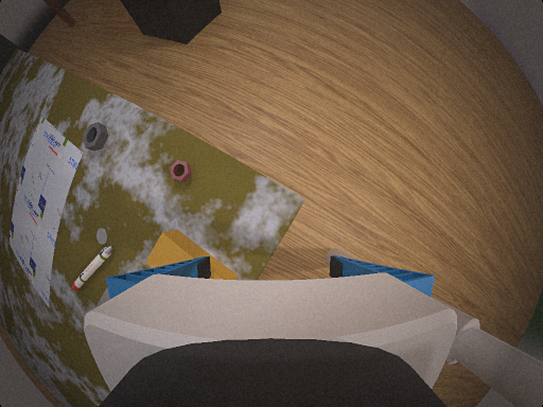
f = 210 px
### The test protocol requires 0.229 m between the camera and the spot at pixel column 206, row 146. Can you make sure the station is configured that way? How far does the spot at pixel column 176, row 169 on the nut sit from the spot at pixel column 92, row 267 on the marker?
0.171 m

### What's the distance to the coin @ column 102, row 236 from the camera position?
0.198 m

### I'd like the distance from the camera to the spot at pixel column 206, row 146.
0.207 m

